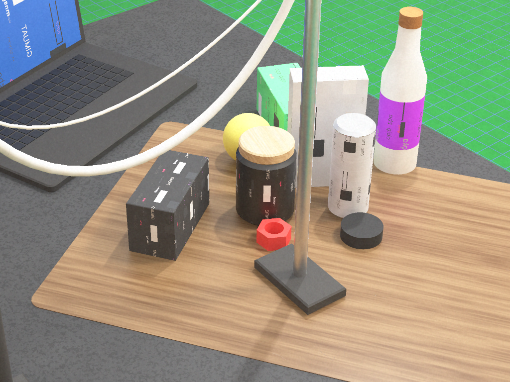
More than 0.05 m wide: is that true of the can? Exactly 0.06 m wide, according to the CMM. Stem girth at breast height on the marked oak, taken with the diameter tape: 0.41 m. Yes
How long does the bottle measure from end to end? It's 0.27 m long.
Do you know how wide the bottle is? 0.07 m
